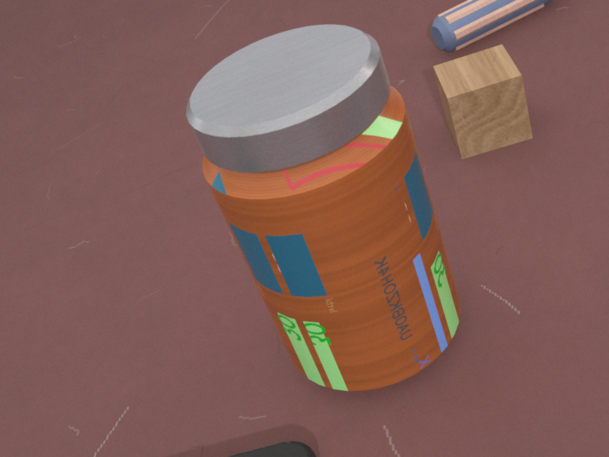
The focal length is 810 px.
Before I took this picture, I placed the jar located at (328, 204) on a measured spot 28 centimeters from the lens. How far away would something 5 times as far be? 140 centimeters.
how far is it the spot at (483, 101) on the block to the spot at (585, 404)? About 18.7 centimeters.
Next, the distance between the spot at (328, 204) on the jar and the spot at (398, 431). About 10.6 centimeters.
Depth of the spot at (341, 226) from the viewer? About 28.6 centimeters.
